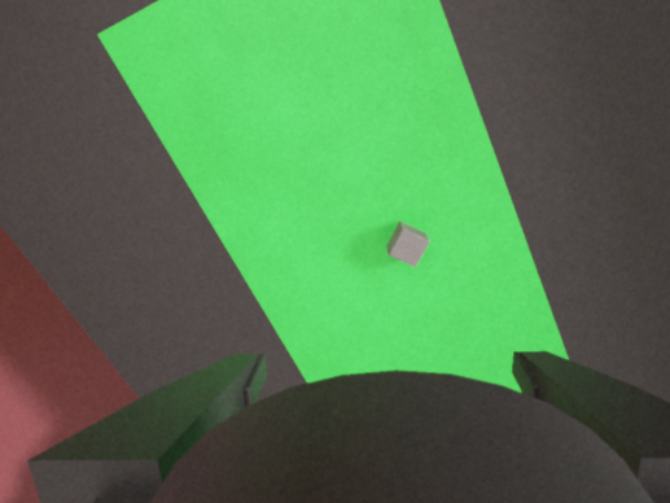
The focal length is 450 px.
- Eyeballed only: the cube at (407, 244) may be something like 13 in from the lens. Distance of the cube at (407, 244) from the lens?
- 14 in
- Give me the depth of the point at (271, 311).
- 16 in
